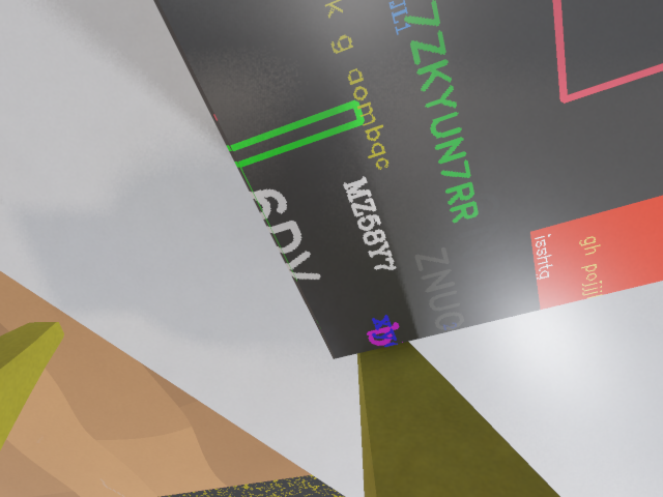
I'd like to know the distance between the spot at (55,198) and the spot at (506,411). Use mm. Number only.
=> 135
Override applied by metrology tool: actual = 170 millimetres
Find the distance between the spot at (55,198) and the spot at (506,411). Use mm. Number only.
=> 170
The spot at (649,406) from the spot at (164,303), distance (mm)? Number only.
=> 181
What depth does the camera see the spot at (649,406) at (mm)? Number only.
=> 158
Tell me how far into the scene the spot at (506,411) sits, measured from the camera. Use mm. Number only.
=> 162
